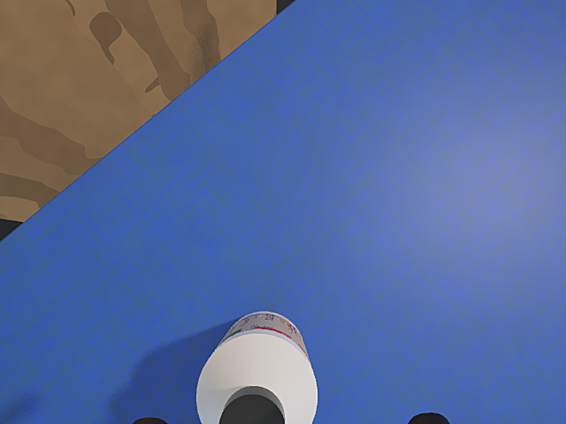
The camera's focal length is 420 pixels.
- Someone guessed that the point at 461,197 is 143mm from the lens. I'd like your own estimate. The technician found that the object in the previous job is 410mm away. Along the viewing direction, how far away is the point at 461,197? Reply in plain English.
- In camera coordinates, the point at 461,197 has a depth of 361mm.
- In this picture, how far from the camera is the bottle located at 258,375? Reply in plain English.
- The distance from the camera to the bottle located at 258,375 is 214mm.
